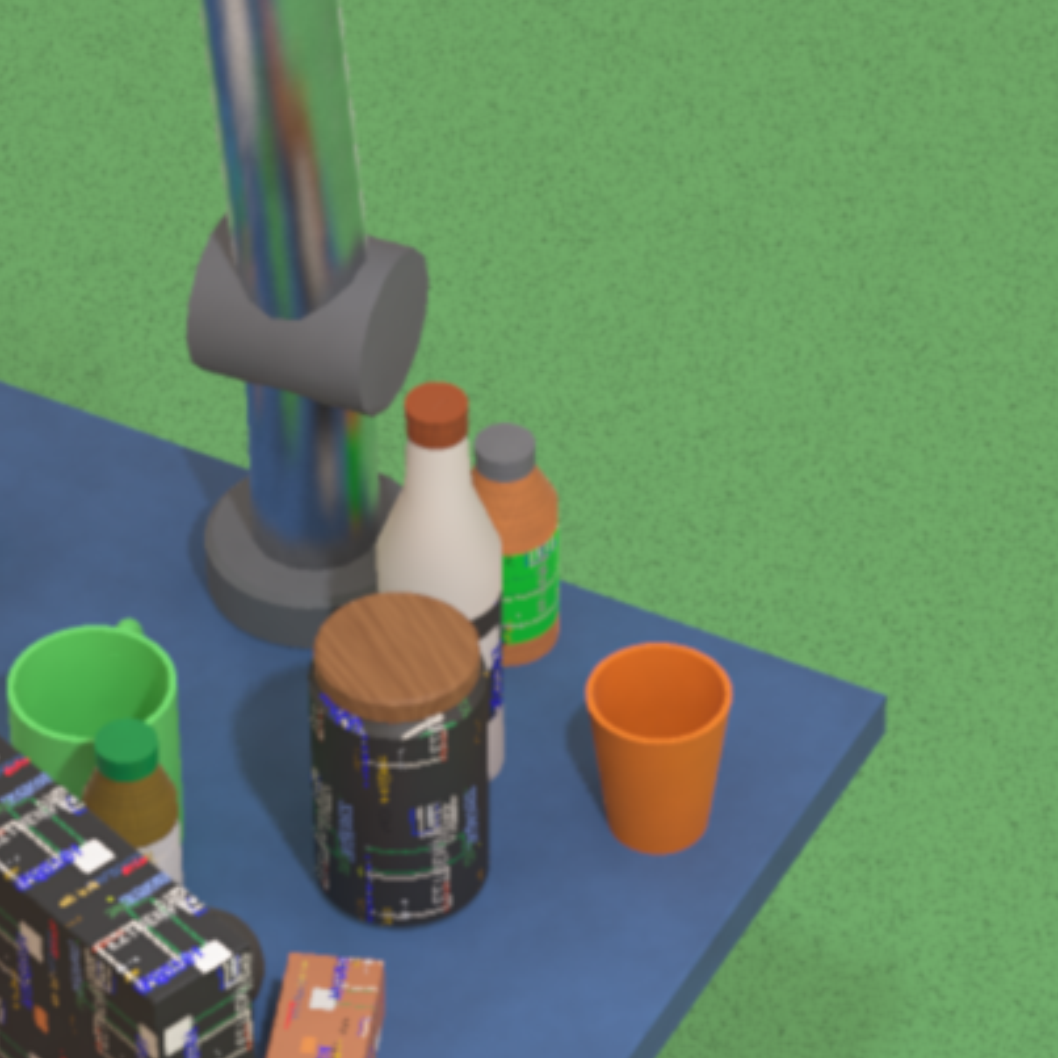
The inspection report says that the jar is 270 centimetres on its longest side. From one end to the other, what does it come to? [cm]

Roughly 16 centimetres. The 270 centimetres figure must have the wrong number or unit.

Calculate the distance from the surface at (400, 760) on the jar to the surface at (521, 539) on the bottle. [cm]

20 centimetres

